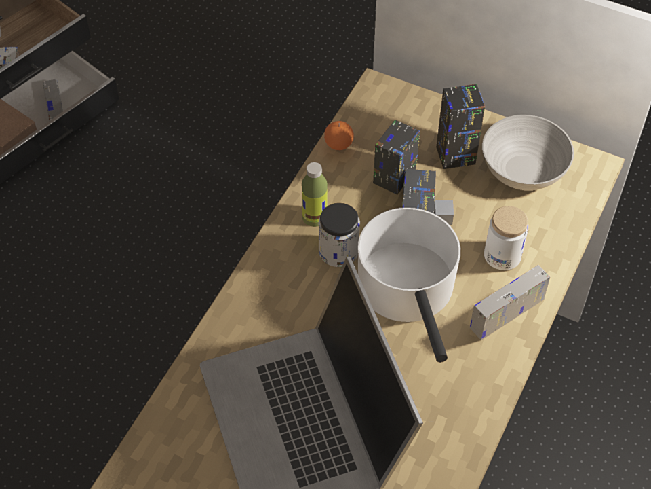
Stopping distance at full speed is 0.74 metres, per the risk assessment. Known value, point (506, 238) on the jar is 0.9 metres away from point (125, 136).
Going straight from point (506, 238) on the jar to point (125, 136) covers 0.9 metres.
